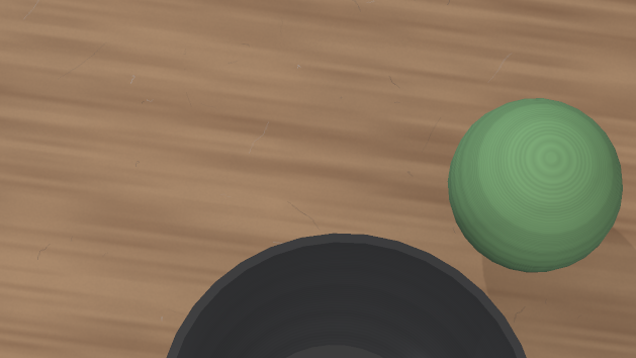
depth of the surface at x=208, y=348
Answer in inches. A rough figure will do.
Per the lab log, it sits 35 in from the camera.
35 in

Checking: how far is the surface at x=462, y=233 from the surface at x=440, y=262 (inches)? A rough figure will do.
about 1 in

